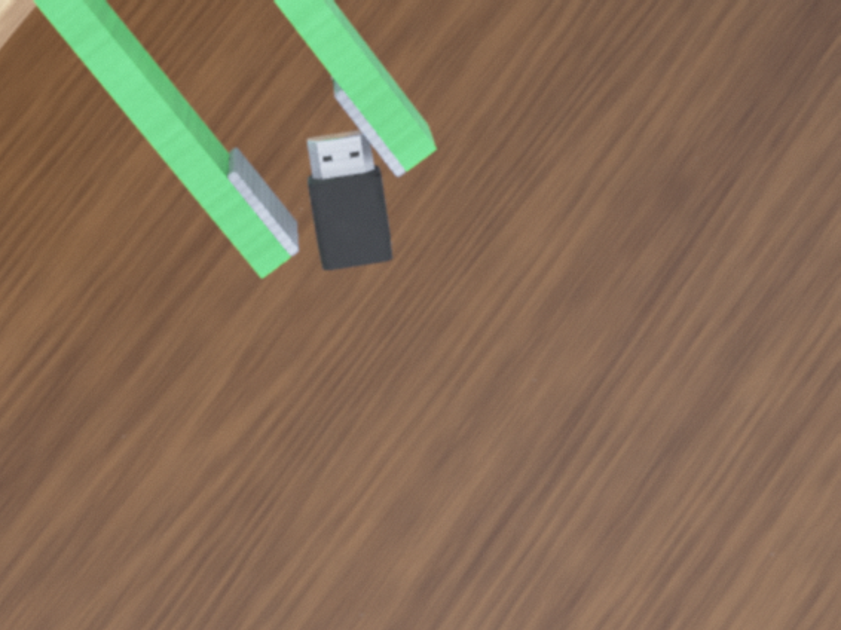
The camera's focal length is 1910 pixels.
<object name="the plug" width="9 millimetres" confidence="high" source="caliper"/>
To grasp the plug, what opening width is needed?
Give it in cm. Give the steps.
Physical size = 0.9 cm, as given
So the width is 0.9 cm.
